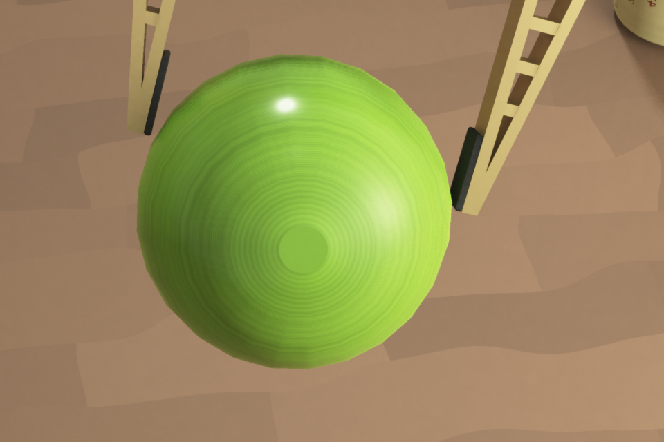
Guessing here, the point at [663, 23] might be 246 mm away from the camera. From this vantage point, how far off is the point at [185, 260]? 349 mm
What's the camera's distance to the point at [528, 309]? 636 mm
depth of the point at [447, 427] 598 mm
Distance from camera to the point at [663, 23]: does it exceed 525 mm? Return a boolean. True
